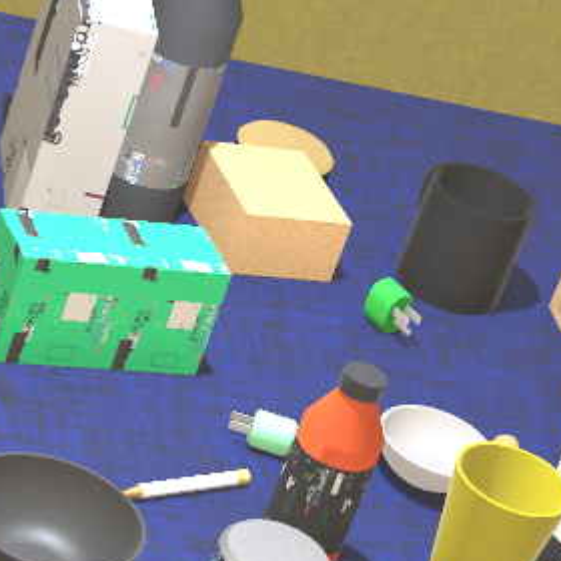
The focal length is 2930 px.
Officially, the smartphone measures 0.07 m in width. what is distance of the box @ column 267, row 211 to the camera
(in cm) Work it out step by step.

Real span ≈ 13.9 cm
Endpoints: (186, 203), (350, 221)
Span in pixels = √((350 - 186)² + (221 - 203)²) = 165 px
Distance = focal length · real span / span in pixels = 2930 · 13.9 / 165 = 246.8 cm
